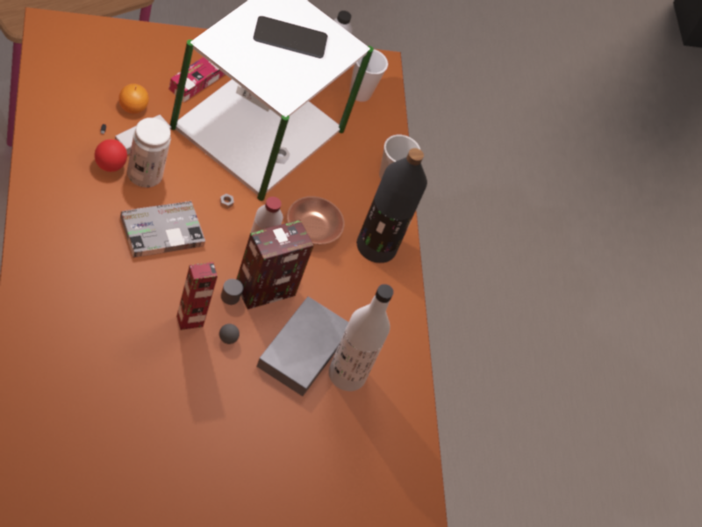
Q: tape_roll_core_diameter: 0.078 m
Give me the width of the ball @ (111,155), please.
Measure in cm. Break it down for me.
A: Distance from the camera ≈ 297.7 cm
Opposite edges: (95, 150), (126, 160)
Span in pixels = √((126 - 95)² + (160 - 150)²) = 33 px
Focal length ≈ 1470 px
True span = distance from the camera × span in pixels / focal length = 297.7 × 33 / 1470 = 6.7 cm
